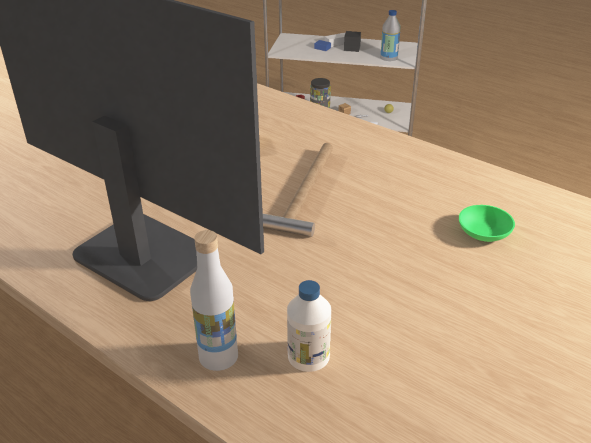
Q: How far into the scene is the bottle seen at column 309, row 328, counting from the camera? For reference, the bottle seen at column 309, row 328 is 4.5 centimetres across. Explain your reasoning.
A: True span ≈ 4.5 cm (given)
Endpoints: (287, 325), (330, 325)
Span in the image = 330 - 287 = 43 px
Focal length ≈ 670 px
Depth = focal length × true span / span in the image = 670 × 4.5 / 43 = 70.1 cm
